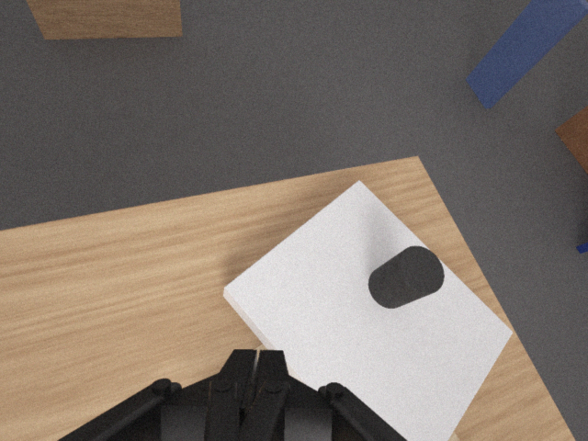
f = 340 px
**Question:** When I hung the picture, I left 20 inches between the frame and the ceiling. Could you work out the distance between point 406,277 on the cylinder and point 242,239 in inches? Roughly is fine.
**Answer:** 7 inches

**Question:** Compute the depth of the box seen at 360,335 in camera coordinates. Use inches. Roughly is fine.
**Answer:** 13 inches

